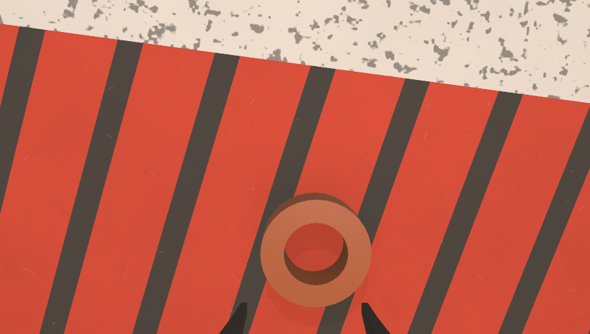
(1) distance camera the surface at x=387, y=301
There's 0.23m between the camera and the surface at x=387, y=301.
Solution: 0.23m
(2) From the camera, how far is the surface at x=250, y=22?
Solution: approx. 0.211m
